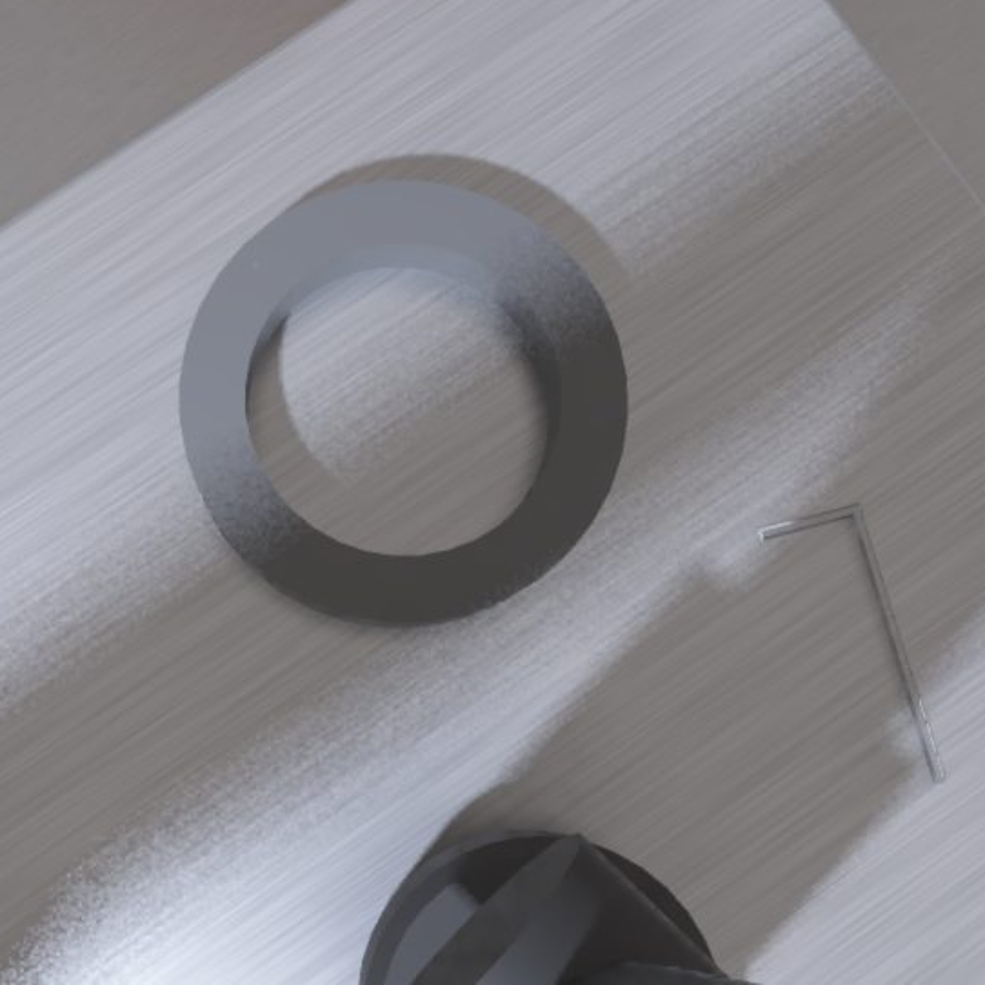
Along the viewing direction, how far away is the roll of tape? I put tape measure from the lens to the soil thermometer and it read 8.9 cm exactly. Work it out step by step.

Real span ≈ 10.7 cm
Edge pixels: (211, 516), (593, 287)
Span in pixels = √((593 - 211)² + (516 - 287)²) = 445 px
Focal length ≈ 1850 px
Distance from the camera = focal length × real span / span in pixels = 1850 × 10.7 / 445 = 44.5 cm
